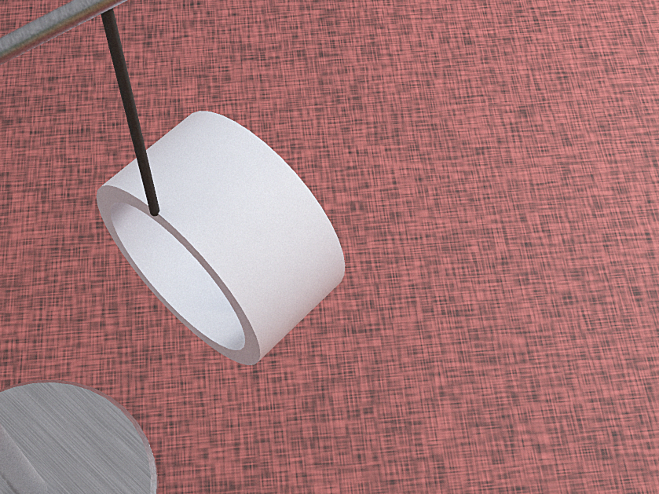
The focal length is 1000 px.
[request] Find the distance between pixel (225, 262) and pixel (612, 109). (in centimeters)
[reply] My estimate is 43.7 centimeters.
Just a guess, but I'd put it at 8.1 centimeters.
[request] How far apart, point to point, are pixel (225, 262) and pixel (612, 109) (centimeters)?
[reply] That's roughly 43.7 centimeters.
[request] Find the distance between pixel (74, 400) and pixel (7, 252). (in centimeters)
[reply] ~12.1 centimeters
